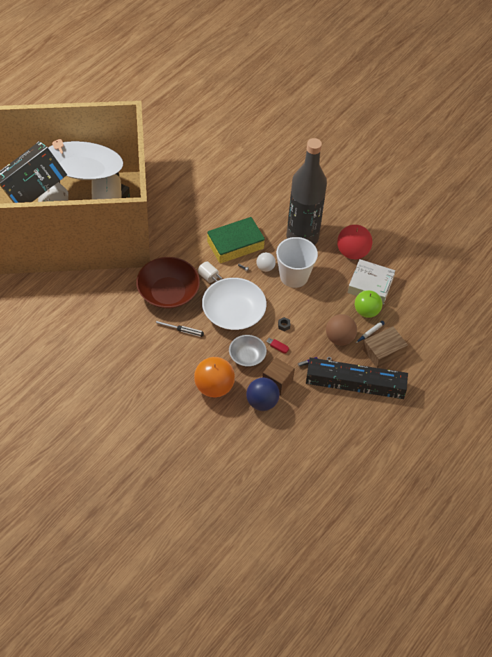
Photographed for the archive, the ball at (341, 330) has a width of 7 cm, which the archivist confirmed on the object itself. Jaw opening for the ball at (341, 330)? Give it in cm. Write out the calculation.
Physical size ≈ 7.0 cm (from the question)
Answer: 7.0 cm
